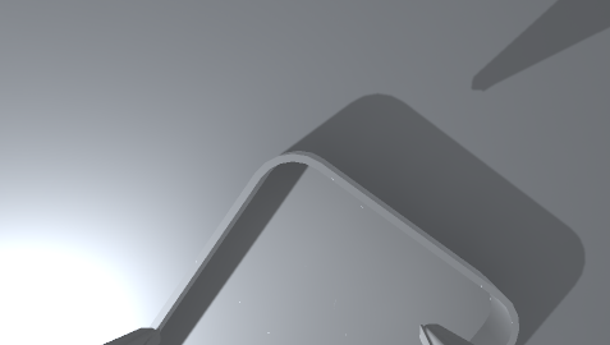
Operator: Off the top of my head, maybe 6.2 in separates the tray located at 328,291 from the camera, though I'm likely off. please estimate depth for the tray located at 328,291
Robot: The camera is 8.9 in from the tray located at 328,291.
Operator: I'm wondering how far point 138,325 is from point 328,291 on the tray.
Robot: I get 3.8 in.
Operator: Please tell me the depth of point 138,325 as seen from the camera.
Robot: Close to 9.4 in.
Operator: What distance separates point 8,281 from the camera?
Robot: I'd estimate 9.5 in.
